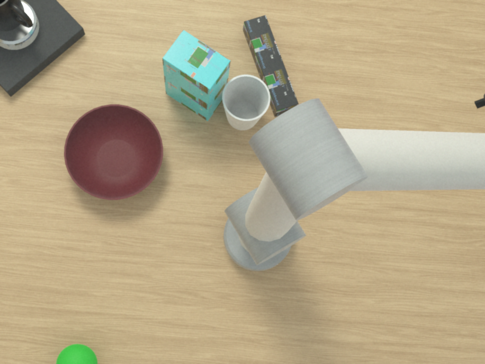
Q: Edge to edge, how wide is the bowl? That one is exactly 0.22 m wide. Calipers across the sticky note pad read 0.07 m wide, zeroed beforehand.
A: 0.22 m
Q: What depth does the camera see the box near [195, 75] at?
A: 1.71 m
